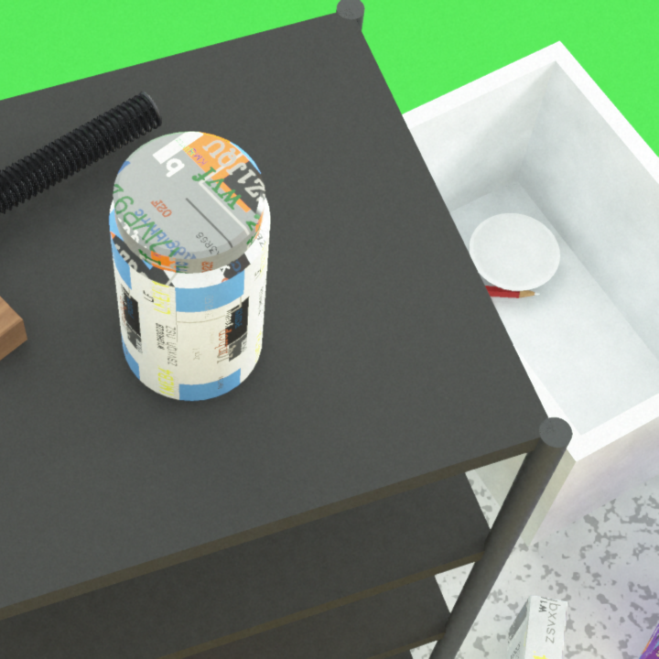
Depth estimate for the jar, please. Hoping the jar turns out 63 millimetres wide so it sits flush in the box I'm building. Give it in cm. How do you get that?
Physical size ≈ 6.2 cm
Edges: (113, 266), (266, 266)
Size in pixels = 266 - 113 = 153 px
Focal length ≈ 1480 px
Distance = focal length × physical size / size in pixels = 1480 × 6.2 / 153 = 60.0 cm
